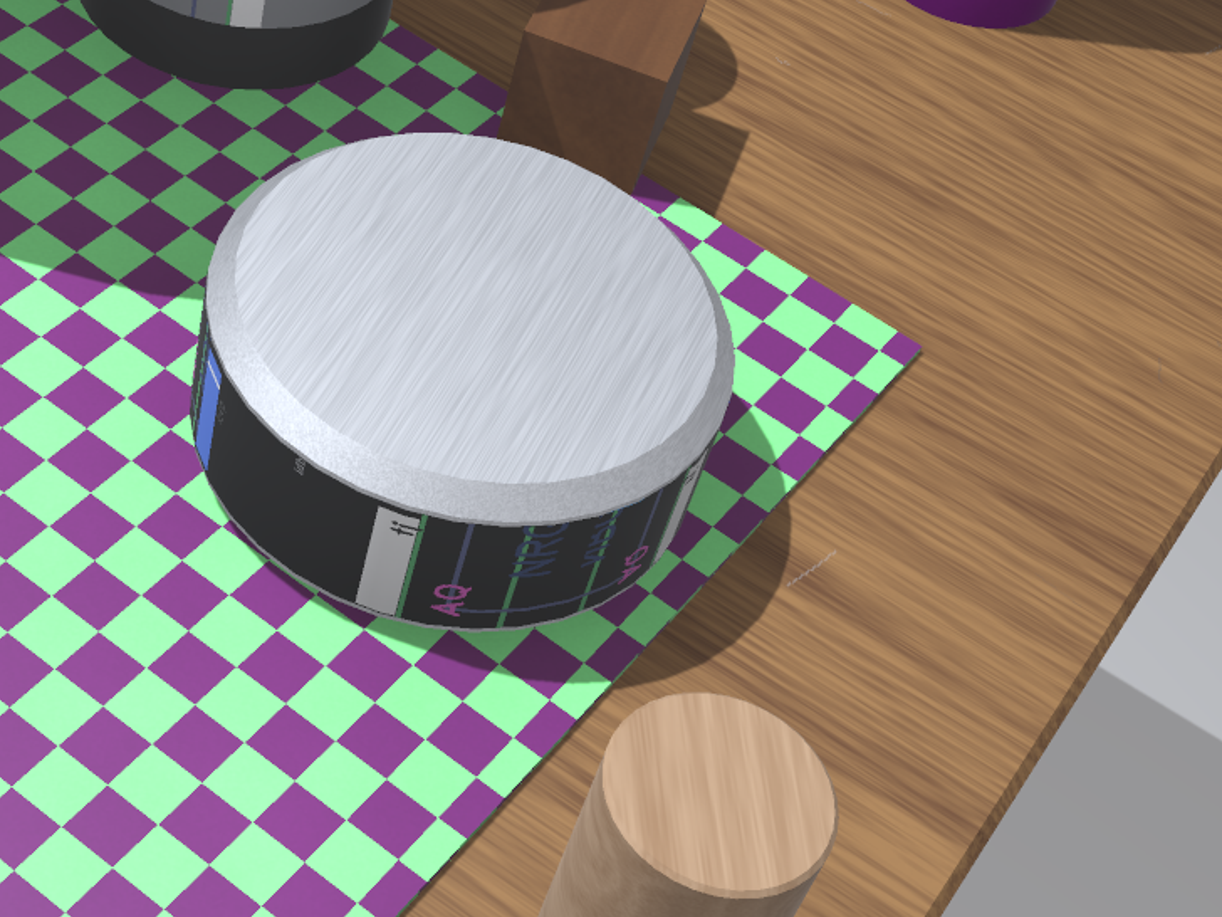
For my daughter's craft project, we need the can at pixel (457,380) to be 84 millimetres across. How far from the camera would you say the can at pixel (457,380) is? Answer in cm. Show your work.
True size: about 8.1 cm
Endpoints: (205, 290), (701, 471)
Size in pixels = sqrt((701 - 205)^2 + (471 - 290)^2) = 528 px
Focal length: about 2310 px
Distance from the camera = focal length * true size / size in pixels = 2310 * 8.1 / 528 = 35.4 cm
